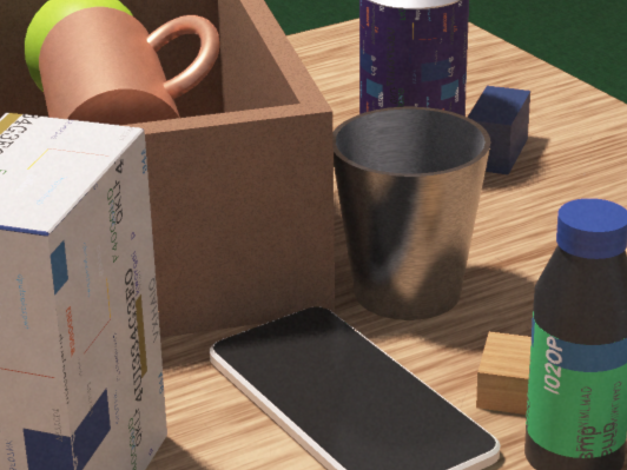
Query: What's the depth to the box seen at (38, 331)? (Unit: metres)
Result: 0.602 m
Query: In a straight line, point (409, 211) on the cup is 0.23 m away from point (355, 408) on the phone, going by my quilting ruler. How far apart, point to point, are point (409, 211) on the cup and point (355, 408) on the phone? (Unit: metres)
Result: 0.23 m
